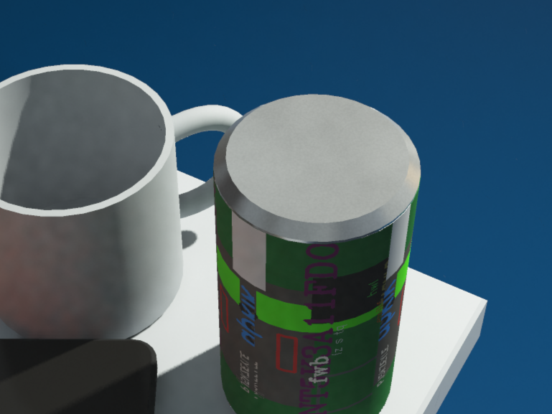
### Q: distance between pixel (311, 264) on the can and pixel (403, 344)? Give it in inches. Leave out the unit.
4.9

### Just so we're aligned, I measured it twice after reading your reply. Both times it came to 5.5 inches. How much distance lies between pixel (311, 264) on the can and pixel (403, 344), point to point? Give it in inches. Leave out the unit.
5.5

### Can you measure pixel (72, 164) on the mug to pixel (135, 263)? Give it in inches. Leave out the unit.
3.4

